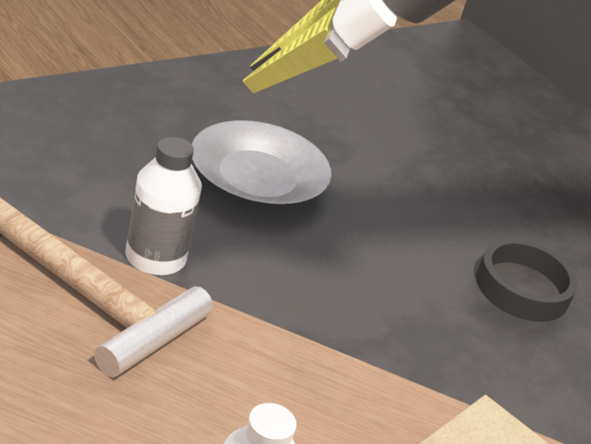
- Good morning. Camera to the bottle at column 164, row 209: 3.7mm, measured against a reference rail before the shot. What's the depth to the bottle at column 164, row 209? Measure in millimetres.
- Roughly 922mm. The 3.7mm figure must have the wrong number or unit.
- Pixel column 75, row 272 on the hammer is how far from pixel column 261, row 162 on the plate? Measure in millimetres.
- Estimated: 282mm.
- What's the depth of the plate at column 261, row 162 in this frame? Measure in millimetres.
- The plate at column 261, row 162 sits about 1130mm away.
